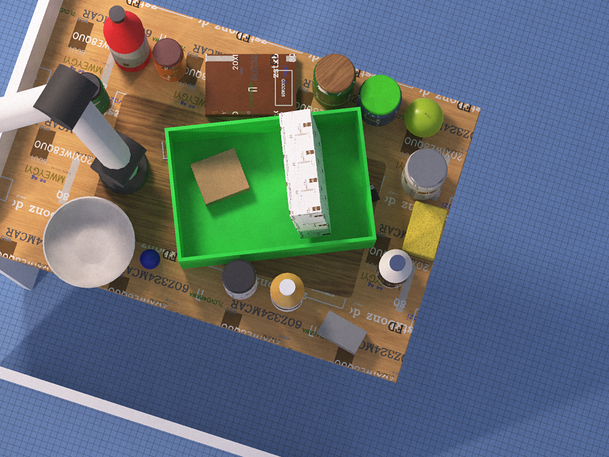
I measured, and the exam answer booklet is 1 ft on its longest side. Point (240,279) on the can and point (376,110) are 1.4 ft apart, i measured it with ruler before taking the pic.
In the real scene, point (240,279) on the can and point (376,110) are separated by 1.4 ft, point to point.
